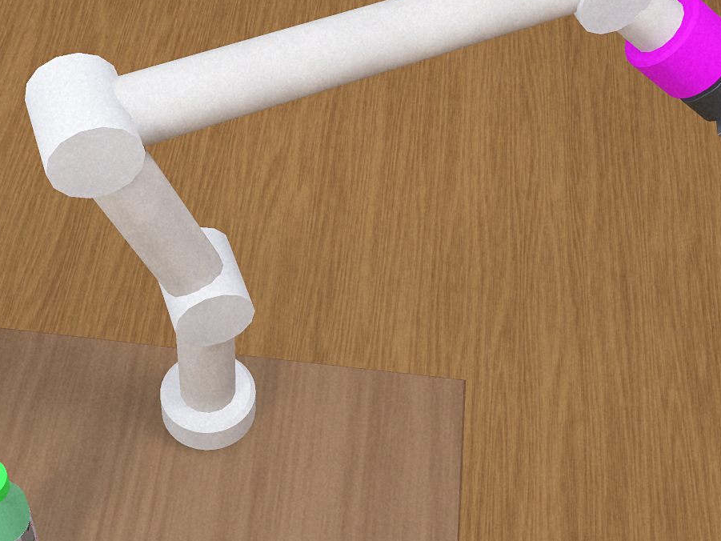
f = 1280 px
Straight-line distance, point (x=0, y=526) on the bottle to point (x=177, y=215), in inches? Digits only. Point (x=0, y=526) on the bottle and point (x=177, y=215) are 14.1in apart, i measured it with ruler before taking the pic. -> 14.1
